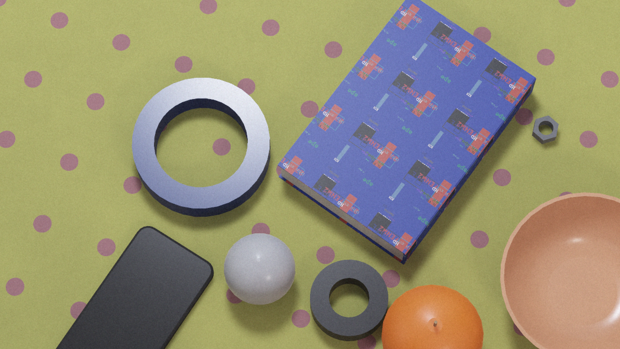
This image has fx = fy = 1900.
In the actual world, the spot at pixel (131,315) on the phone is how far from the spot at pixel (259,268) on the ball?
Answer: Roughly 0.12m in a straight line.
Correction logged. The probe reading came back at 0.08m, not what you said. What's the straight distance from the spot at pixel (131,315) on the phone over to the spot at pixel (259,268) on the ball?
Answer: Based on your figure, 0.08m.
